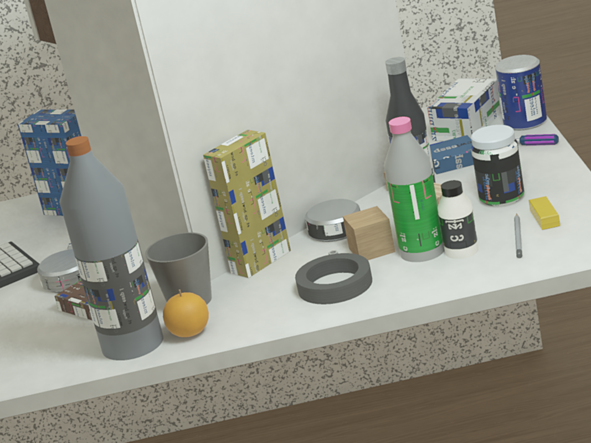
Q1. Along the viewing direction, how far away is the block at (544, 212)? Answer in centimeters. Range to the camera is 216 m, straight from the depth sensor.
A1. 216 m can't be right. It looks like about 216cm.

